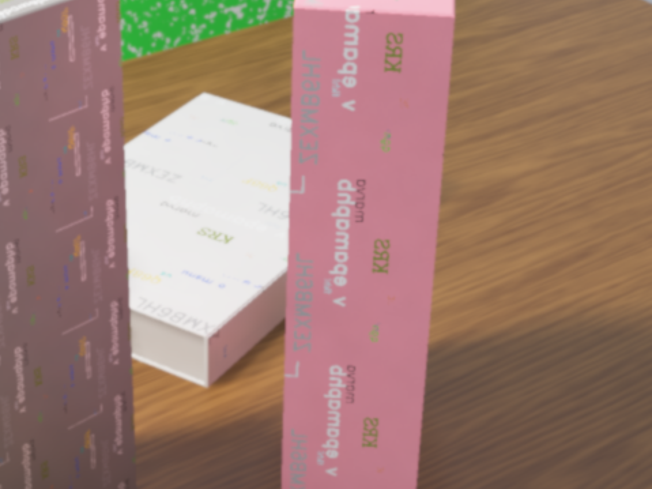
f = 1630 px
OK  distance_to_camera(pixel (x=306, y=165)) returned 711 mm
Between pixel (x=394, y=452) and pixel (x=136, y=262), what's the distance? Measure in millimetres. 369 mm
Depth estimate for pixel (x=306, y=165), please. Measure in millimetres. 711 mm
